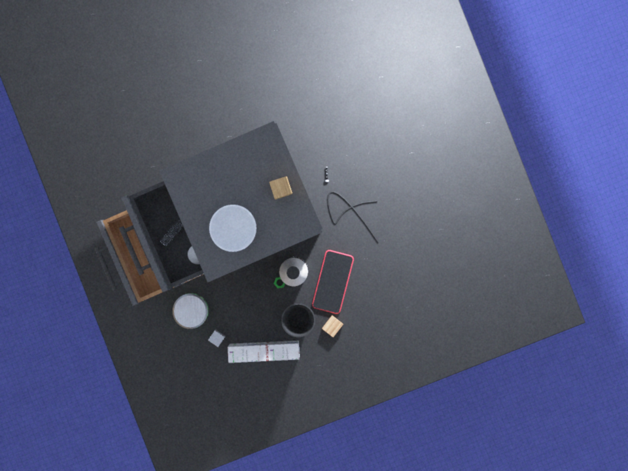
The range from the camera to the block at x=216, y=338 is 327 centimeters.
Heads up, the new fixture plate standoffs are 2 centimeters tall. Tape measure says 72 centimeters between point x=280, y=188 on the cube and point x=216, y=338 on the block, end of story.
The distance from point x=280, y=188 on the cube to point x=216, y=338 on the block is 72 centimeters.
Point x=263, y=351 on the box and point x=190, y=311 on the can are 21 centimeters apart.
